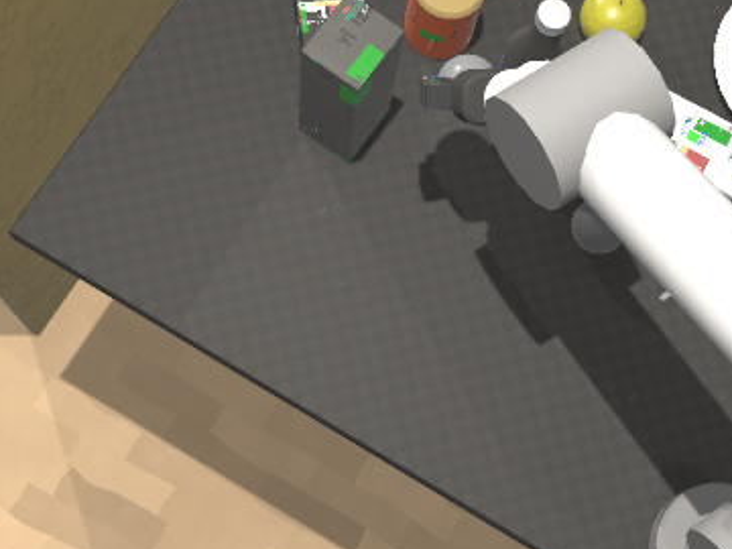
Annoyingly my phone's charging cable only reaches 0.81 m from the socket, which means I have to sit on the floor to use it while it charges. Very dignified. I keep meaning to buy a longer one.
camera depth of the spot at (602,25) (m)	1.4
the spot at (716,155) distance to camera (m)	1.36
